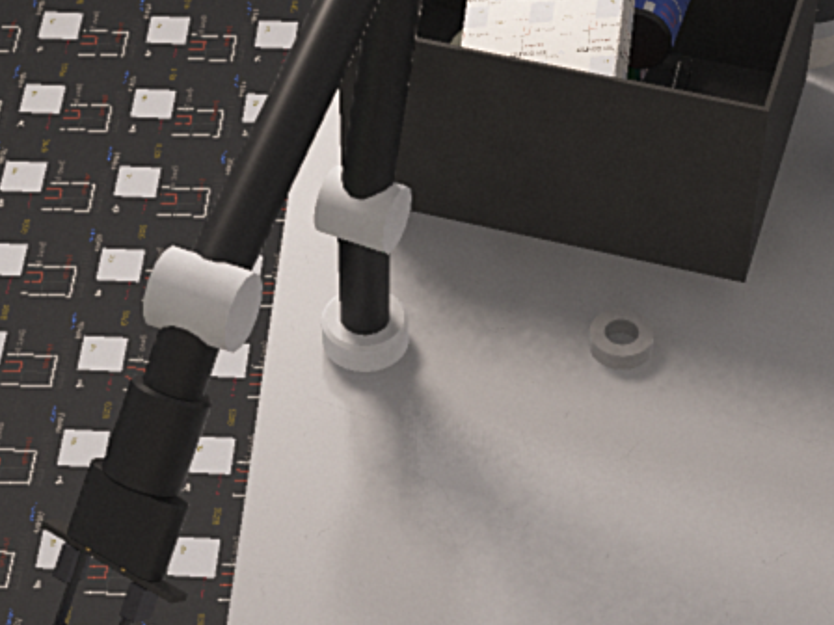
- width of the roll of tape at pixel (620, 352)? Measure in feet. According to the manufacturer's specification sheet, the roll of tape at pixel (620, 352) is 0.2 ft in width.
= 0.2
